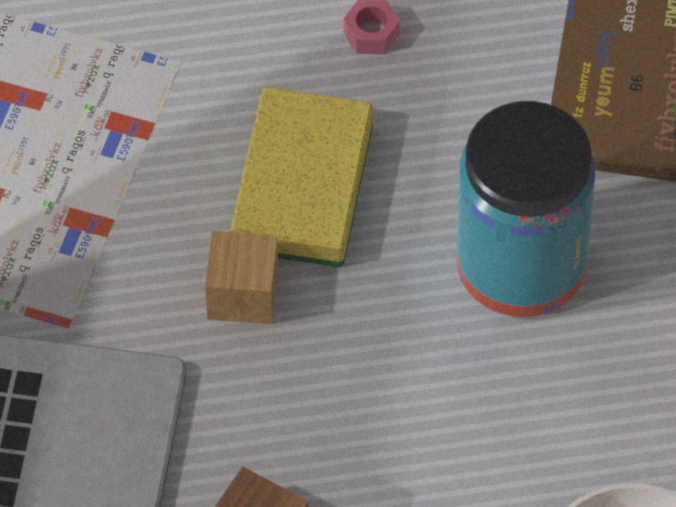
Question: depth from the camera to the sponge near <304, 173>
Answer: Approx. 248 centimeters

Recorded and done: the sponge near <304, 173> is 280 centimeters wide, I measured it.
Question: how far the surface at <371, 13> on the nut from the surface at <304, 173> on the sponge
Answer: Approx. 14 centimeters

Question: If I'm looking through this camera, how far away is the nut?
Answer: Approx. 258 centimeters

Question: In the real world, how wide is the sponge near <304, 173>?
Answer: About 7 centimeters, going by the photo. Is 280 centimeters a typo?

